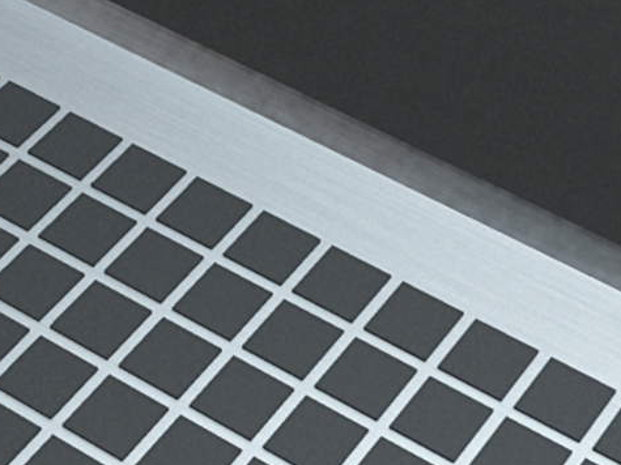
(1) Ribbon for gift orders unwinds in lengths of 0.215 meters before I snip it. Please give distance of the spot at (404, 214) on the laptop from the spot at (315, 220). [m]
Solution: 0.02
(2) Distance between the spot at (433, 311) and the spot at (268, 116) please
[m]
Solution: 0.071
